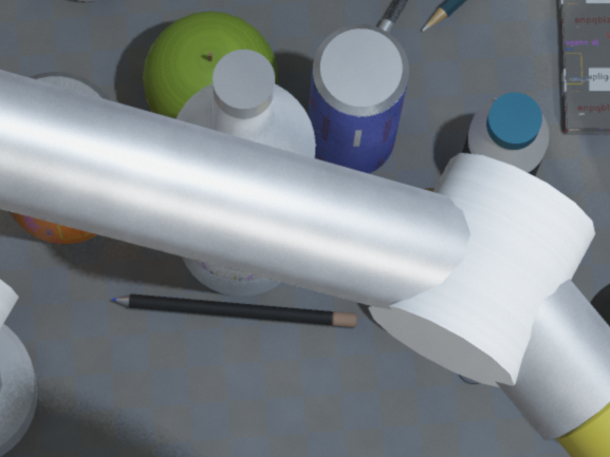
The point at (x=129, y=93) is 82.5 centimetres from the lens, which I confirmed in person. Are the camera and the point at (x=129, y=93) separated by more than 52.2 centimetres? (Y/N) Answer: Y
